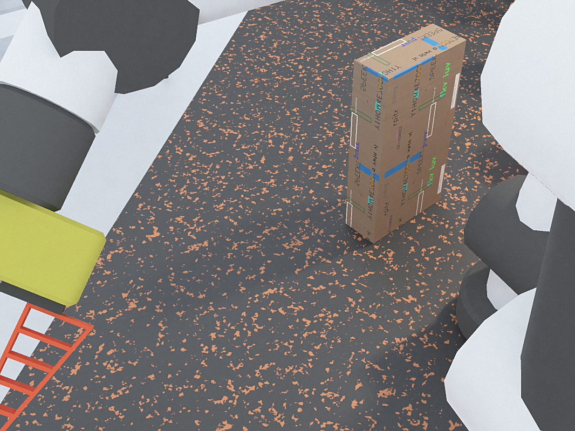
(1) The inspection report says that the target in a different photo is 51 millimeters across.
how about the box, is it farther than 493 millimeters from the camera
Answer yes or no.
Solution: Yes.
